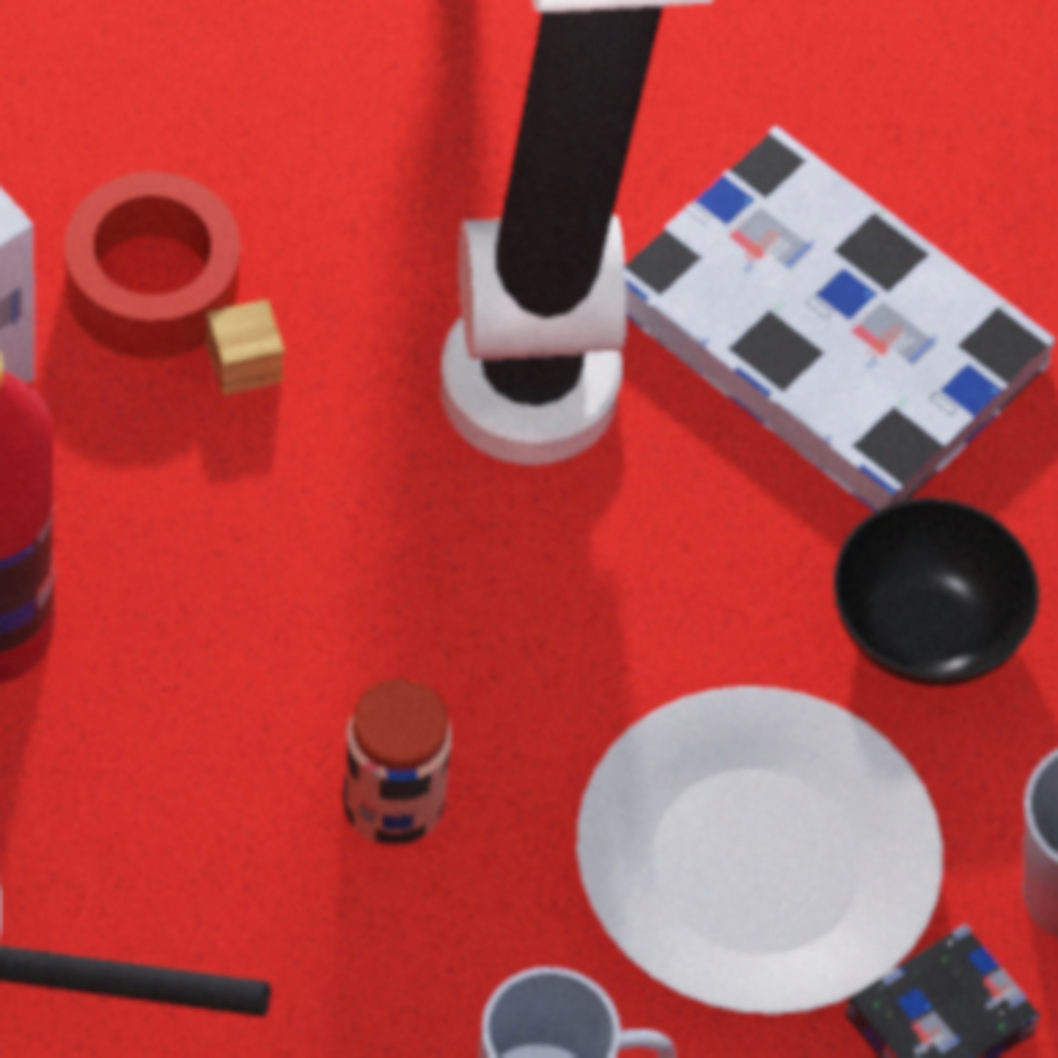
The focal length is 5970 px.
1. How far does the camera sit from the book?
Roughly 3.79 meters from the viewpoint.
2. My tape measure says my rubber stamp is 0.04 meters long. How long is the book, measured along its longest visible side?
It measures roughly 0.24 meters.
